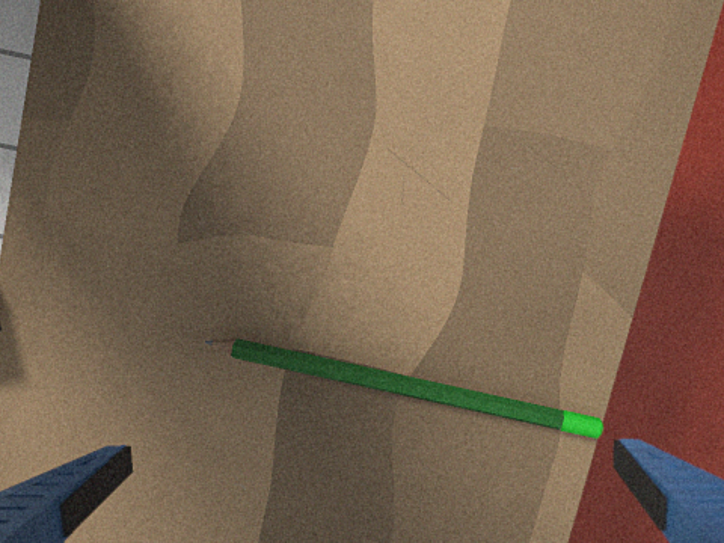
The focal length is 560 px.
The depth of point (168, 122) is 205 millimeters.
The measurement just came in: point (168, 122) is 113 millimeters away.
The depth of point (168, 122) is 113 millimeters.
